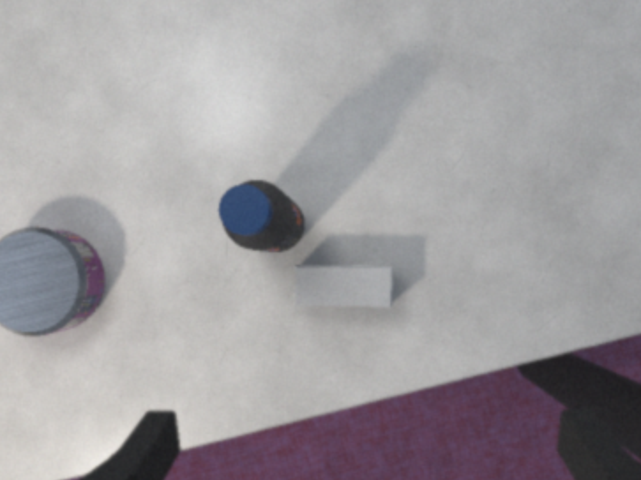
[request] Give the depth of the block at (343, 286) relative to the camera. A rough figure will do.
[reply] Around 37 centimeters
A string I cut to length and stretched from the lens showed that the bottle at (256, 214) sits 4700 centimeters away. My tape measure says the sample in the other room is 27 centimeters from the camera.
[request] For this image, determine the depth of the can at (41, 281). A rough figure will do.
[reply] Around 38 centimeters
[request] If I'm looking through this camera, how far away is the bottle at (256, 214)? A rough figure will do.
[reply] It looks closer to 29 centimeters, so I'd double-check that 4700 centimeters.
